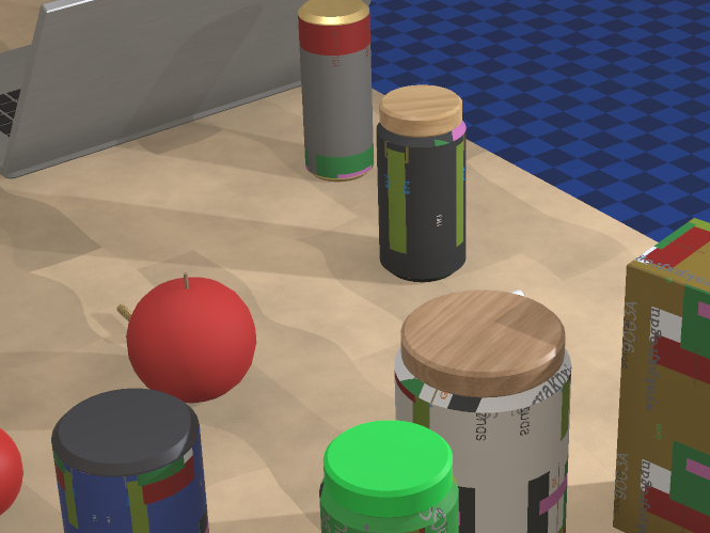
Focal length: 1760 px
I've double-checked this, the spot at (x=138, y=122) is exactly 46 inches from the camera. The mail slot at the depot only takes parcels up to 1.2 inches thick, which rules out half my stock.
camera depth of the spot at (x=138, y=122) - 46 inches
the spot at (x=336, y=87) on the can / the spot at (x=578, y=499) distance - 14 inches
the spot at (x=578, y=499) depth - 32 inches
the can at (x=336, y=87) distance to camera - 43 inches
